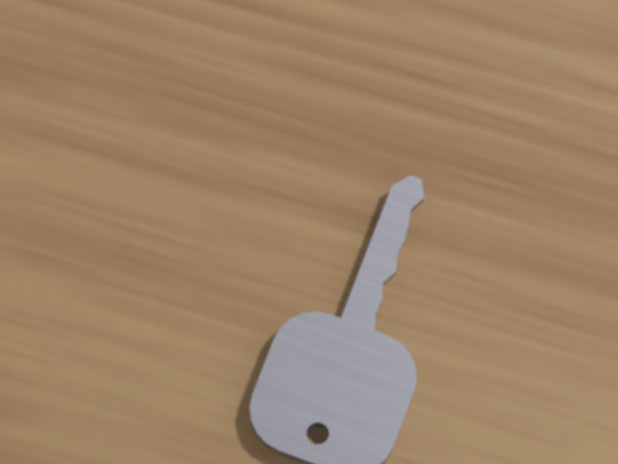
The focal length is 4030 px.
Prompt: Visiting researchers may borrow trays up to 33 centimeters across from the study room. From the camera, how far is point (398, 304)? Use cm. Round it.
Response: About 72 centimeters

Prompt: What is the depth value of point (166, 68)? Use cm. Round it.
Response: About 73 centimeters

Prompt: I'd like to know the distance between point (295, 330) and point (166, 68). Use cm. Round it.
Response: About 6 centimeters

